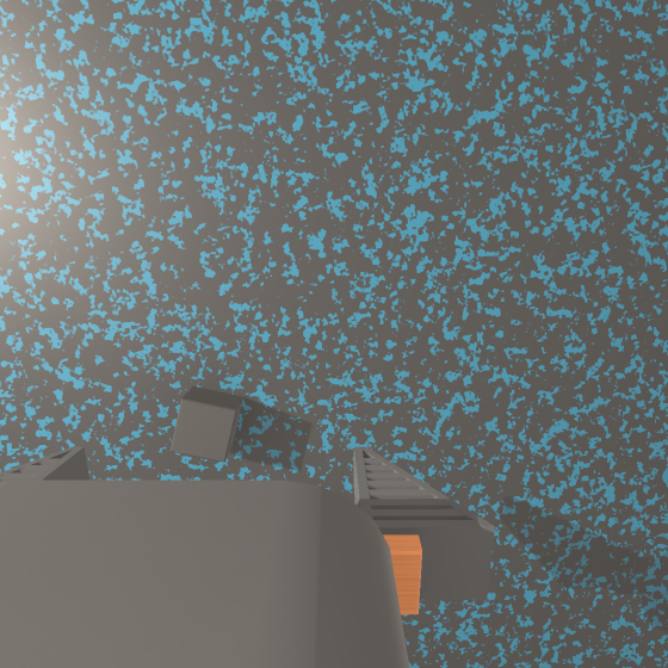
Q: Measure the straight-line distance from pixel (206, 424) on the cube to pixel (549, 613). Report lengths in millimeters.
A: 263
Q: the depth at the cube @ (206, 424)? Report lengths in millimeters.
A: 247
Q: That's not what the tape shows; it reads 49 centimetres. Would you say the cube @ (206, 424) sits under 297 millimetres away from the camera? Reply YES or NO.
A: NO.
